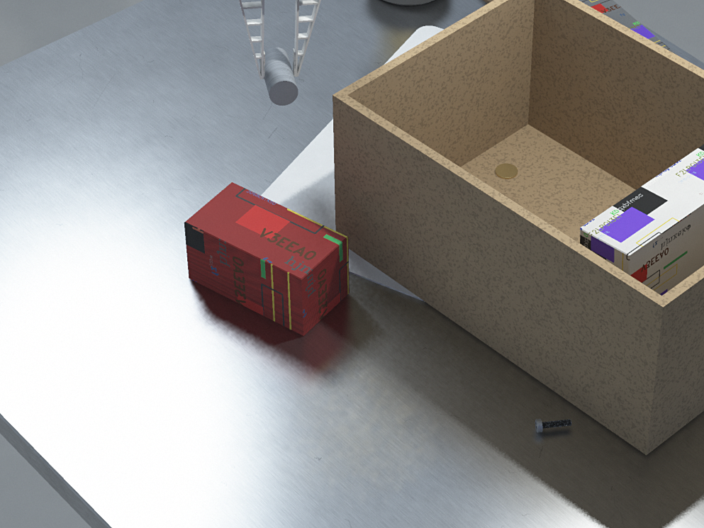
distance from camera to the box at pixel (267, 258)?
1.93 m
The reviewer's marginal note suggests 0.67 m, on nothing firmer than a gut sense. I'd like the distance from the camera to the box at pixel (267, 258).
1.93 m
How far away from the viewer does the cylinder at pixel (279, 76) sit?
2.02 m
